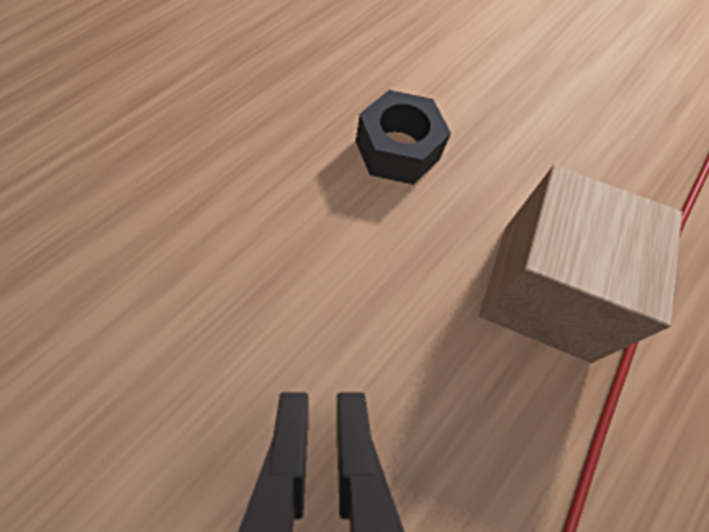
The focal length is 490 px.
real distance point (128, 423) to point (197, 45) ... 20.3 centimetres.
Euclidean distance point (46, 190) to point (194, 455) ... 14 centimetres.
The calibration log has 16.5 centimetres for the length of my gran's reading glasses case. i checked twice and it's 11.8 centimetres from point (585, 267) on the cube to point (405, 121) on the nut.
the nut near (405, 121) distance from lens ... 24.7 centimetres.
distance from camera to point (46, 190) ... 21.8 centimetres.
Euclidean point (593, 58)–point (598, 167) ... 8.3 centimetres.
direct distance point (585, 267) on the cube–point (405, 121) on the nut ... 11.8 centimetres.
